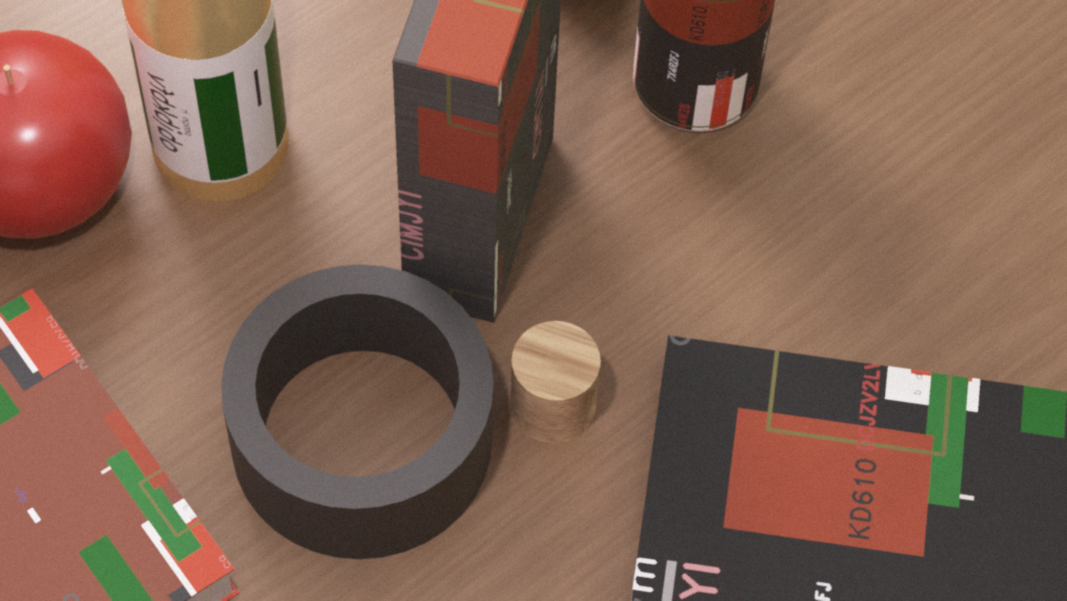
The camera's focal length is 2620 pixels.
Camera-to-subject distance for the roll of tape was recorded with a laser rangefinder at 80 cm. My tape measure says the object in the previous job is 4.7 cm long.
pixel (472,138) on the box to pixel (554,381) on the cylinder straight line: 9 cm
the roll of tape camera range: 80 cm
